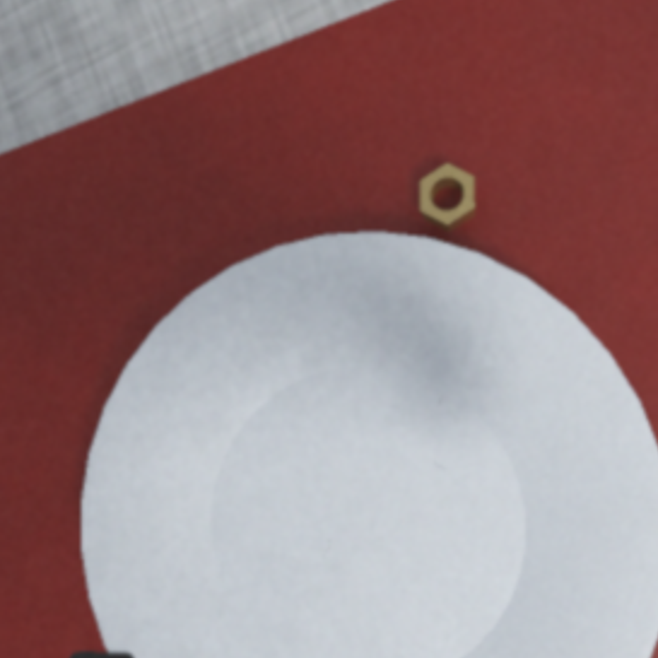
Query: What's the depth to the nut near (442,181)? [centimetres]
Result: 22.1 cm
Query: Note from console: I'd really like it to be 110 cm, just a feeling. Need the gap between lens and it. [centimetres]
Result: 22.1 cm
